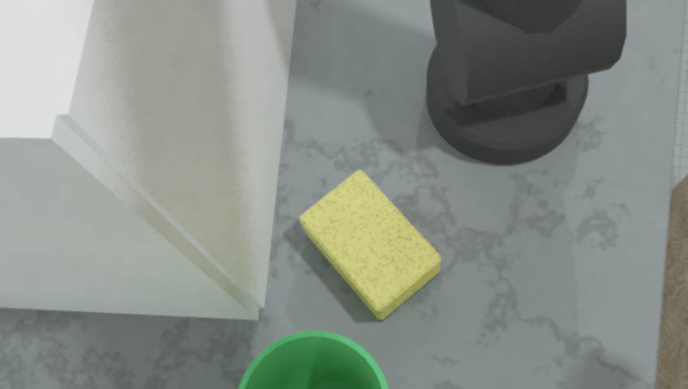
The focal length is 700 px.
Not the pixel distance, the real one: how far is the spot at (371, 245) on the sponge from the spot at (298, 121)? About 13.4 centimetres
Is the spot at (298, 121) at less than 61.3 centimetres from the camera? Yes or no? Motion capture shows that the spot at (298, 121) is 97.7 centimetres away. No
